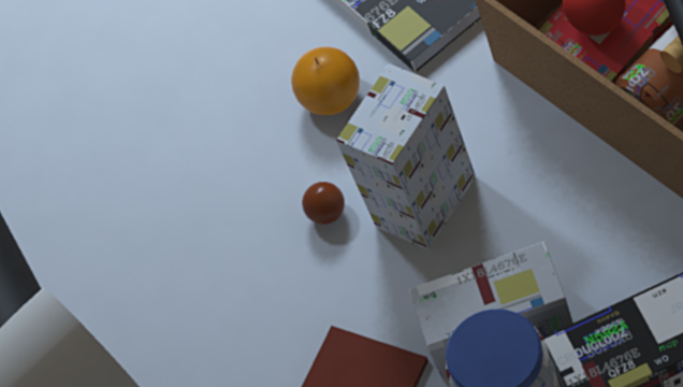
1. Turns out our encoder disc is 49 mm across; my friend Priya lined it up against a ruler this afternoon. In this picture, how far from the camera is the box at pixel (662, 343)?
1586 mm
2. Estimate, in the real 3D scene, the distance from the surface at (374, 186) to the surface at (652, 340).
301 mm
